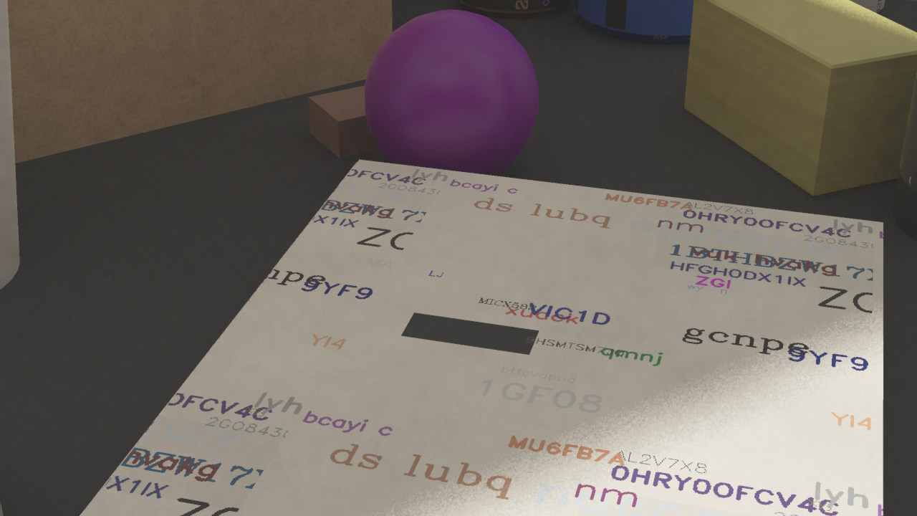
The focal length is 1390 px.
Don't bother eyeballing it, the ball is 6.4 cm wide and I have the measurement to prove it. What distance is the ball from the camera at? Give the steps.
True size: about 6.4 cm (from the question)
Endpoints: (366, 79), (538, 100)
Apparent size = sqrt((538 - 366)^2 + (100 - 79)^2) = 173 px
Depth = focal length * true size / apparent size = 1390 * 6.4 / 173 = 51.4 cm
